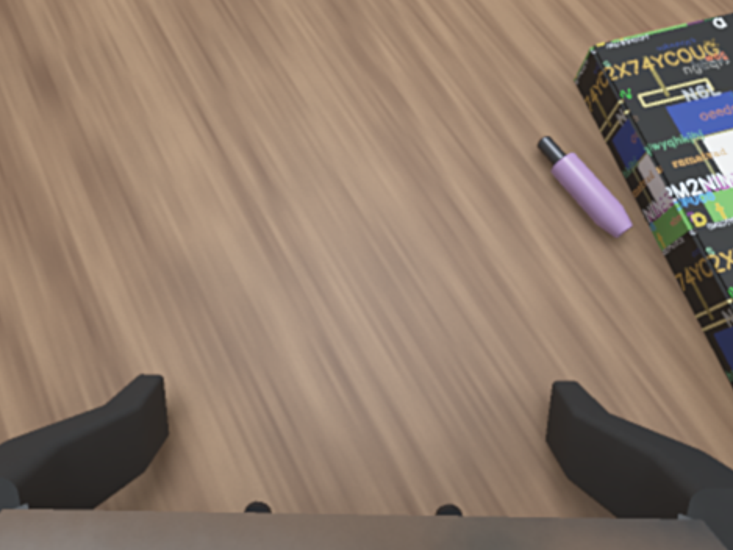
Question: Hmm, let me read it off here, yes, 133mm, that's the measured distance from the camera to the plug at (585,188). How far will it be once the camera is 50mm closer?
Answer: 83mm

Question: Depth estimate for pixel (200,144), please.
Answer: ~148mm

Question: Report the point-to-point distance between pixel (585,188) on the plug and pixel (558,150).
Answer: ~13mm

